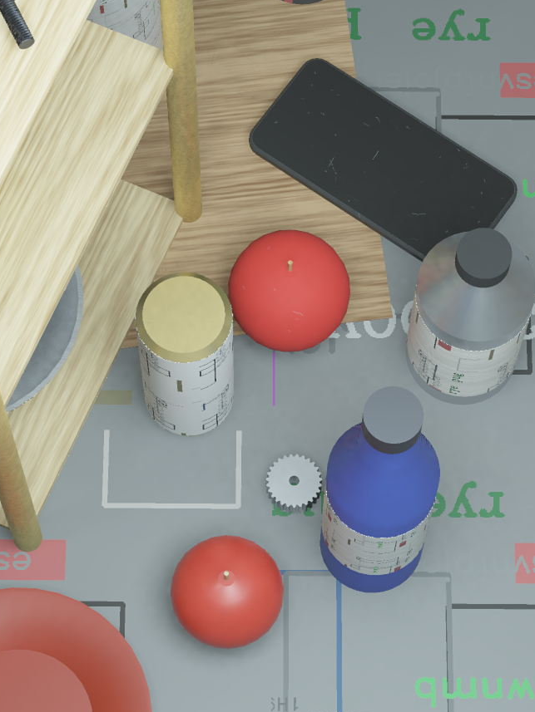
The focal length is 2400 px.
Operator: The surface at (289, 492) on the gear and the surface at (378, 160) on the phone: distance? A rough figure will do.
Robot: 0.2 m
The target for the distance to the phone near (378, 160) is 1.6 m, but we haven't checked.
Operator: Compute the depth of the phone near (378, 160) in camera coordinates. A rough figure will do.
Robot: 1.5 m
